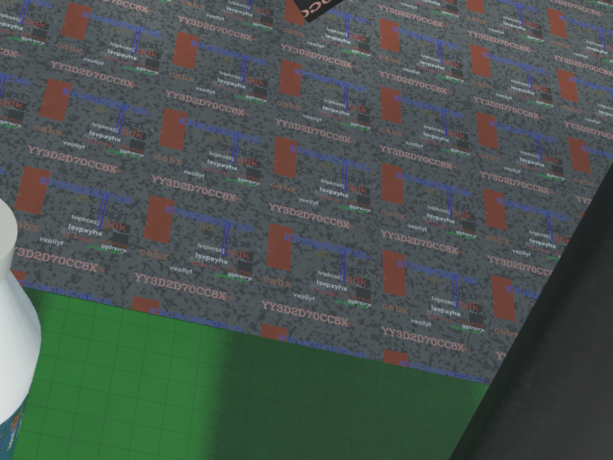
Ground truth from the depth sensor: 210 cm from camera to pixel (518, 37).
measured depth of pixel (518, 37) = 210 cm
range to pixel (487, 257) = 171.8 cm
